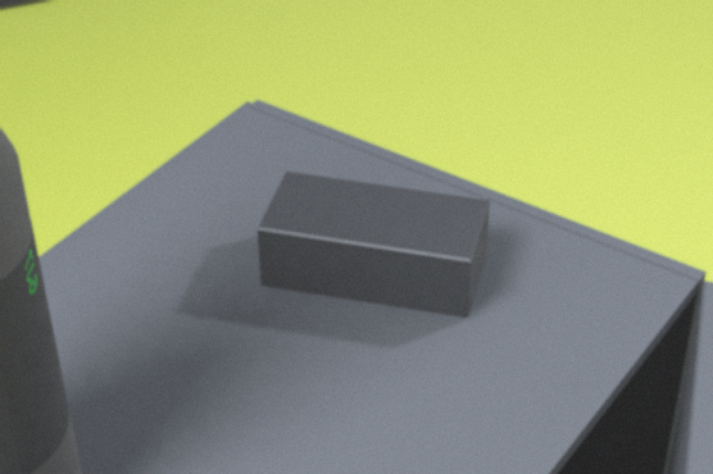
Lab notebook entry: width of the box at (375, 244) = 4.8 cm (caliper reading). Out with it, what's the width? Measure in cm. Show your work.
Real size = 4.8 cm (from the question)
No estimate is needed, so the answer is 4.8 cm.
